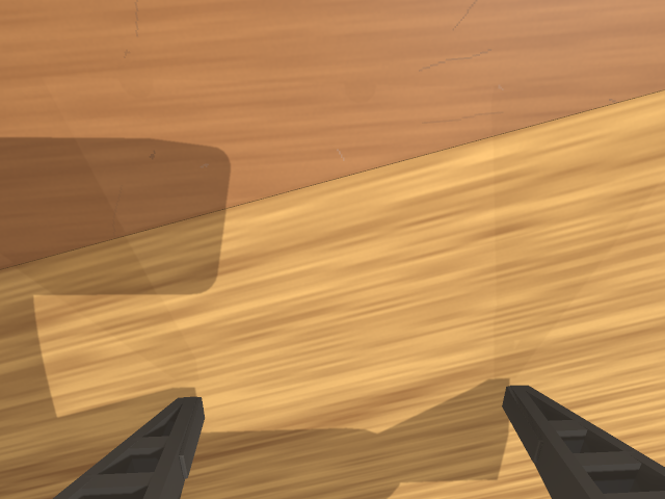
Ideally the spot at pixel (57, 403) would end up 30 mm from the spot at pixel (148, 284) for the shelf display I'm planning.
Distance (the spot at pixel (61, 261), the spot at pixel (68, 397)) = 38 mm
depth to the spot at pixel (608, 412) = 113 mm
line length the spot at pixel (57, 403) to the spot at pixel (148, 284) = 44 mm
